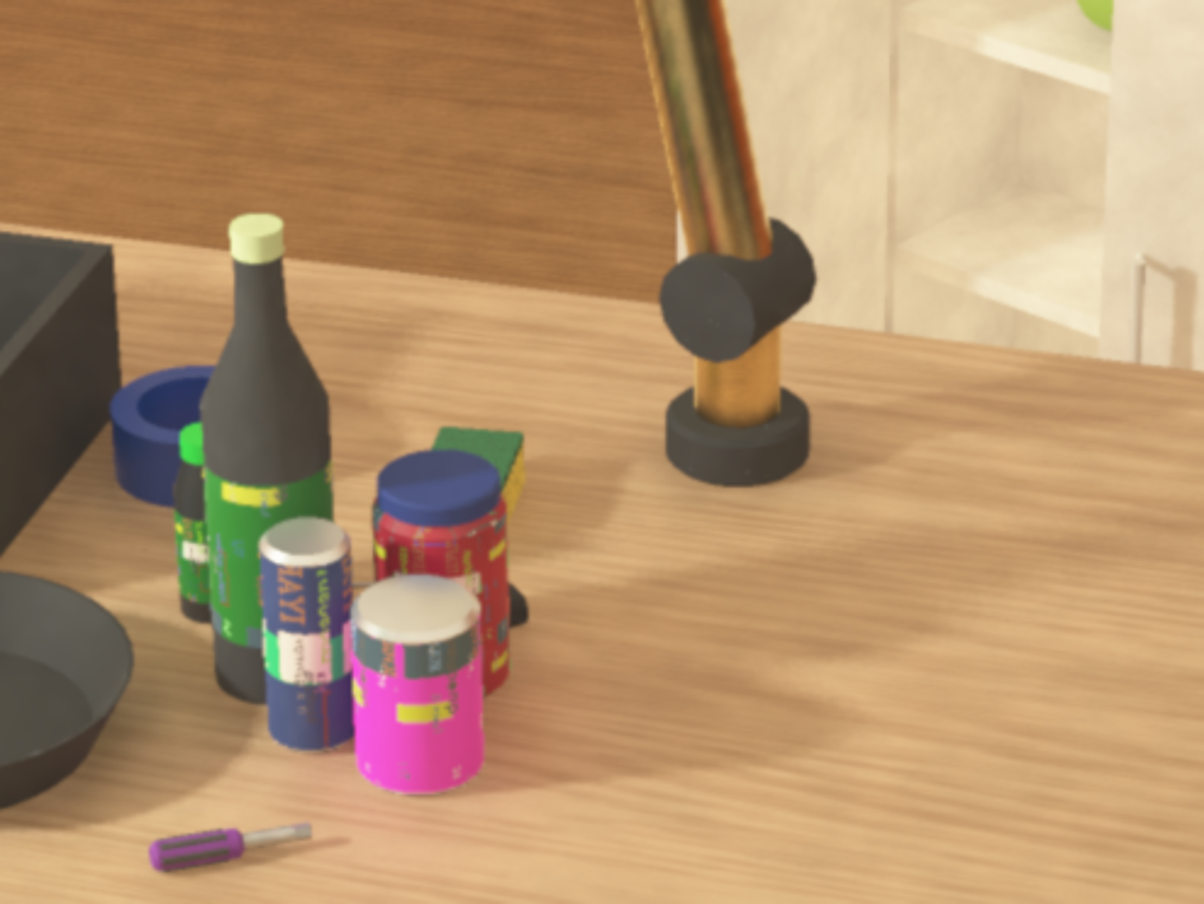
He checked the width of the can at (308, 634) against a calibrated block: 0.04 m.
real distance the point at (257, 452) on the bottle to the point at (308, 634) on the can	0.09 m.
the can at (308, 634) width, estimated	0.04 m.
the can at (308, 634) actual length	0.11 m.
